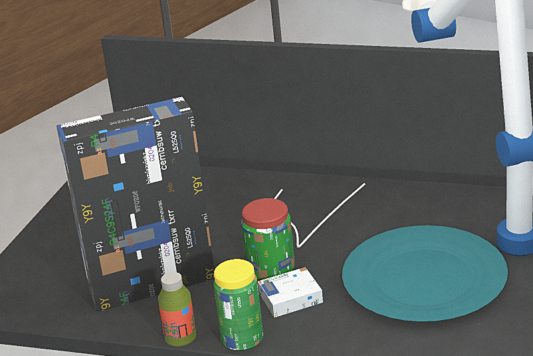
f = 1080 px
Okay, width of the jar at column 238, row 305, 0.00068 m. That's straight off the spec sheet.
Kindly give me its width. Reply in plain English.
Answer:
That 0.00068 m doesn't fit this picture. I'd estimate 0.06 m.
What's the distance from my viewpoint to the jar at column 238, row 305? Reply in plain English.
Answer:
Roughly 1.56 m.
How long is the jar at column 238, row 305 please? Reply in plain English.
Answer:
Probably 0.14 m.
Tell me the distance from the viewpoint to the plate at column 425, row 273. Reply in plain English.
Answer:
The camera is 1.74 m from the plate at column 425, row 273.
